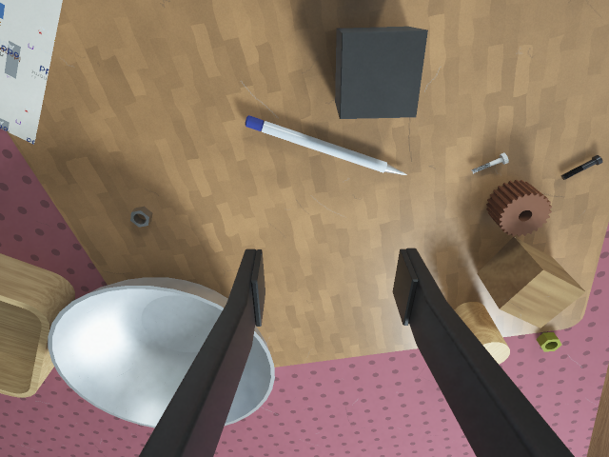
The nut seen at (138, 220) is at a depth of 26 cm.
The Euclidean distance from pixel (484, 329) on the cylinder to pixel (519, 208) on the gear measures 10 cm.
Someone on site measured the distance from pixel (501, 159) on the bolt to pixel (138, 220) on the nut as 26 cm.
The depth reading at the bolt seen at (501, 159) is 24 cm.
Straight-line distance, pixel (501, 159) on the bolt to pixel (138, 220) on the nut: 26 cm.
